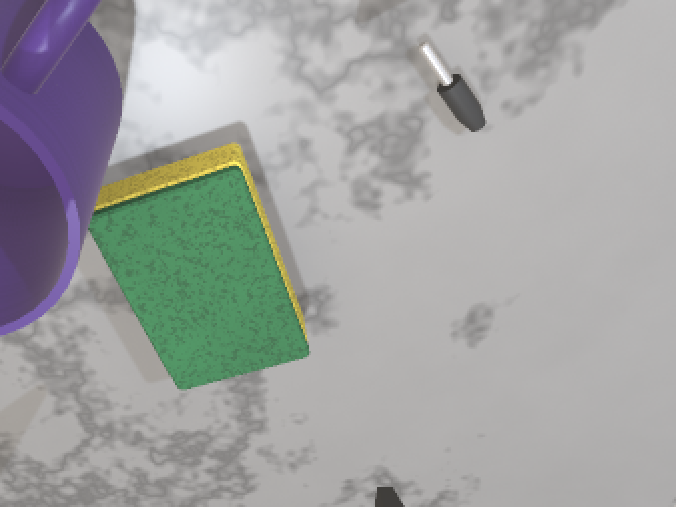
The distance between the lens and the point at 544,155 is 273 millimetres.
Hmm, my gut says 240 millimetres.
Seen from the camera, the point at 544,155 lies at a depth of 273 millimetres.
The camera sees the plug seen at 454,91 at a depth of 242 millimetres.
